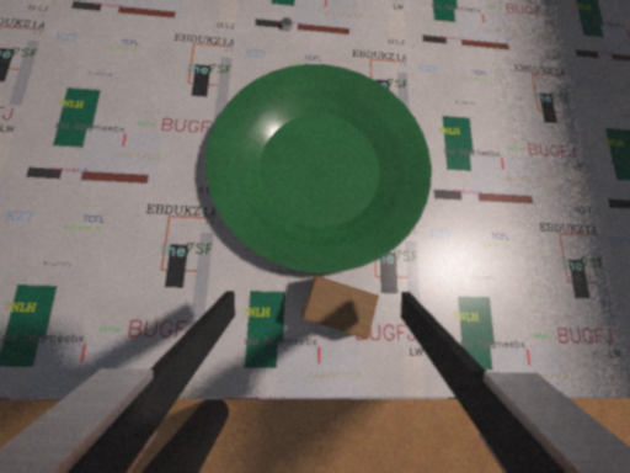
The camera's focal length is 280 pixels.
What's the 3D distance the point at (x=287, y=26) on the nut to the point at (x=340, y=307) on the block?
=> 0.253 m
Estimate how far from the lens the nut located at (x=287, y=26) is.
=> 0.259 m
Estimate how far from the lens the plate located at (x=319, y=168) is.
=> 0.231 m
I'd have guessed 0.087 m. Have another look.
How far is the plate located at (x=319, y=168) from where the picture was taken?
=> 0.231 m
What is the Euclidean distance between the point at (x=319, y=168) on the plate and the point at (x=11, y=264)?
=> 0.233 m
